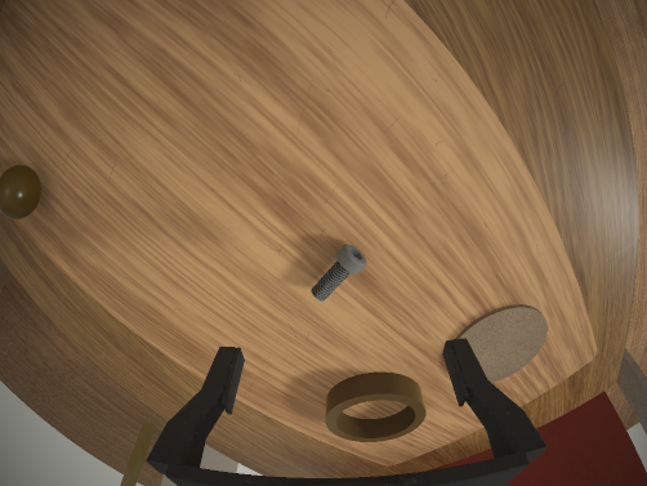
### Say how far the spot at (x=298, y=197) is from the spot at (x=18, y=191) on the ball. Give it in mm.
212 mm

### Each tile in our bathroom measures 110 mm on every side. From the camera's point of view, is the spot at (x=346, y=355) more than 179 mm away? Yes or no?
Yes

